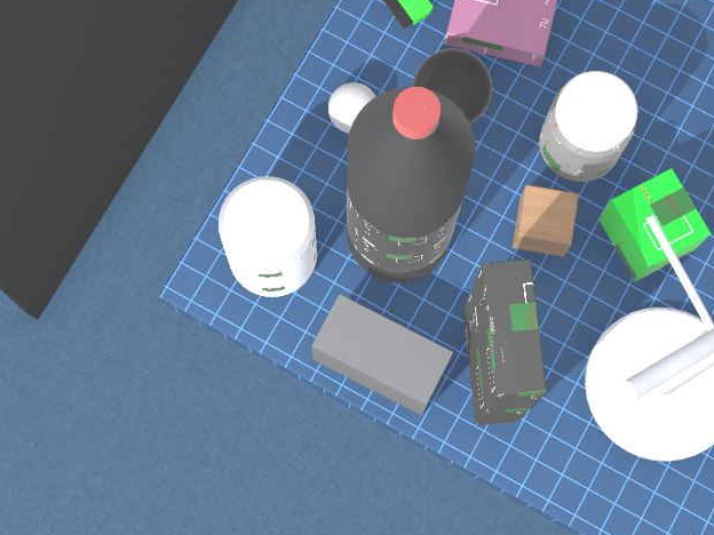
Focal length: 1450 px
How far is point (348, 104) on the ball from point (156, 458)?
95.5 cm
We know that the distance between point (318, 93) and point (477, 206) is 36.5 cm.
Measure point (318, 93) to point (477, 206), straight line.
36.5 cm
